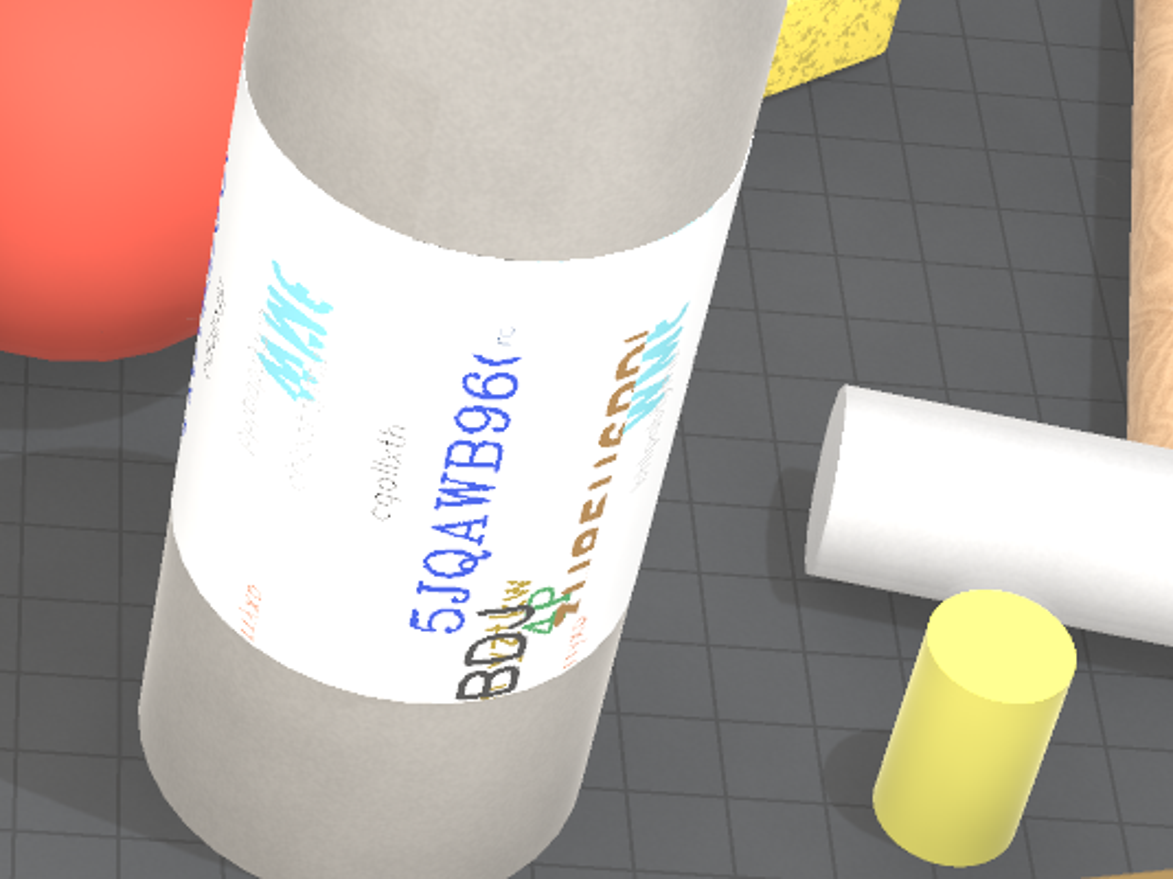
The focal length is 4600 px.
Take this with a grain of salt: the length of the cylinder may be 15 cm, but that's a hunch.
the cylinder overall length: 3.8 cm
